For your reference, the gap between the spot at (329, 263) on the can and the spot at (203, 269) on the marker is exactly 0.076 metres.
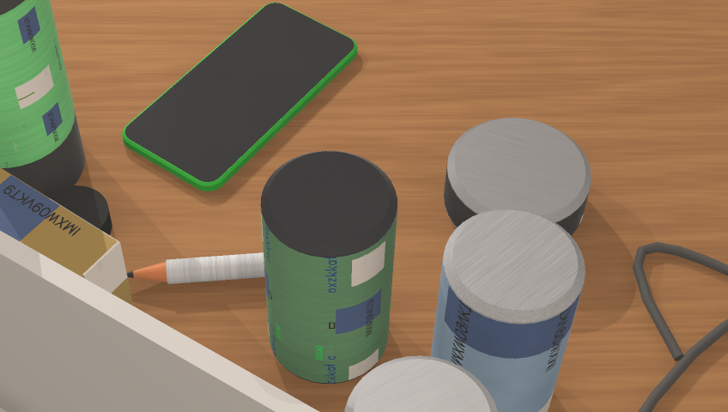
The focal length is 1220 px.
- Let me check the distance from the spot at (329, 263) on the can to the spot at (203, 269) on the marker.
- 0.076 metres
